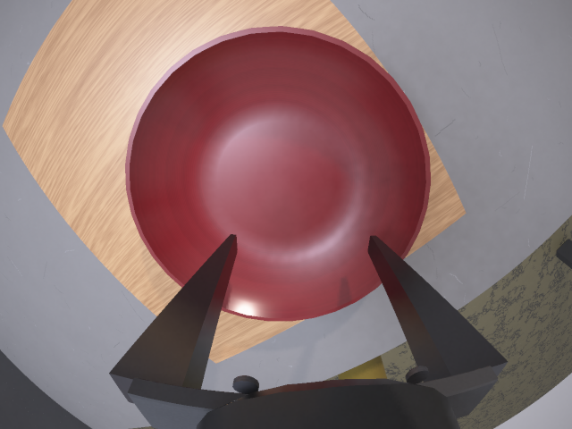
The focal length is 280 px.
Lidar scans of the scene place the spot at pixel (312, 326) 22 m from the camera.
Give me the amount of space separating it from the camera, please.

22 m can't be right. It looks like about 21.8 cm.

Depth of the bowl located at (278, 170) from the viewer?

approx. 16.5 cm

